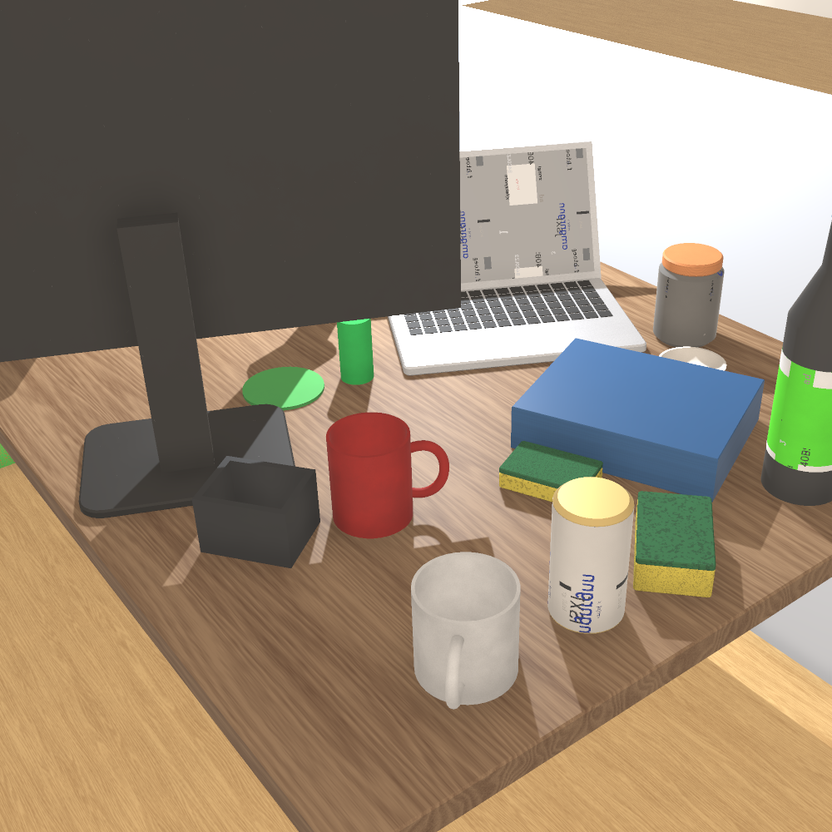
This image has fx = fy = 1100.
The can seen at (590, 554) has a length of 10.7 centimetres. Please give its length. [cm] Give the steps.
Actual size = 10.7 cm (as stated)
Answer: 10.7 cm
